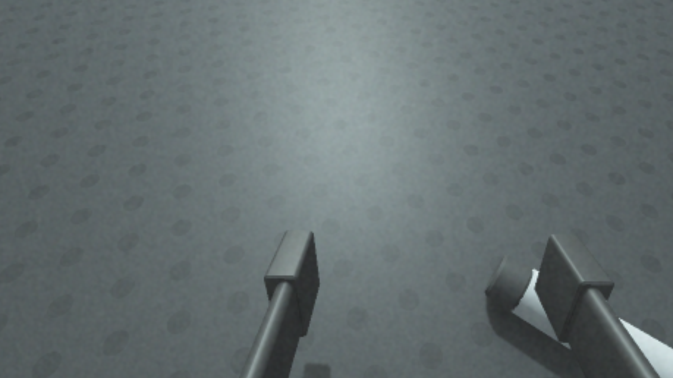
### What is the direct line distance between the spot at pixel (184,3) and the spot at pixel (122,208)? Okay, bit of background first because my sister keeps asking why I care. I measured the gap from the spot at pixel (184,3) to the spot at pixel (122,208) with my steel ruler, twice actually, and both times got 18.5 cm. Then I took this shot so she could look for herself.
18.5 cm.

